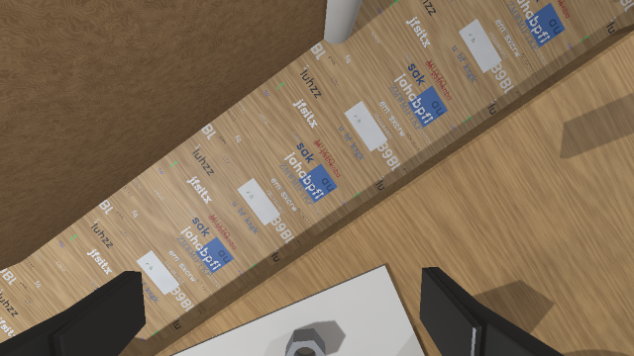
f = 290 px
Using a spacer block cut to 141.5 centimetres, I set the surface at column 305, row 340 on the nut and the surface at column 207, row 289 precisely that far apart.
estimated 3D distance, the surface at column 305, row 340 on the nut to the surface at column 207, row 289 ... 141.5 centimetres
